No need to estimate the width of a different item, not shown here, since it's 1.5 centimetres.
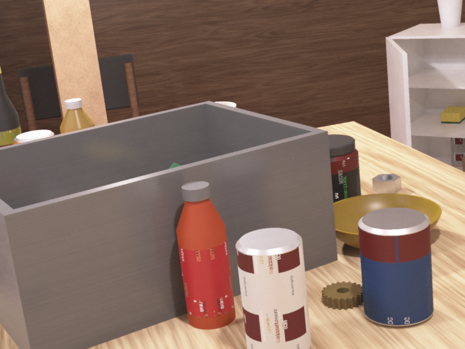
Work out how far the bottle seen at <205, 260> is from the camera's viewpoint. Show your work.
Real size ≈ 5.3 cm
Opposite edges: (179, 258), (228, 252)
Size in pixels = √((228 − 179)² + (258 − 252)²) = 49 px
Focal length ≈ 830 px
Distance from the camera = focal length × real size ÷ size in pixels = 830 × 5.3 ÷ 49 = 89.8 cm
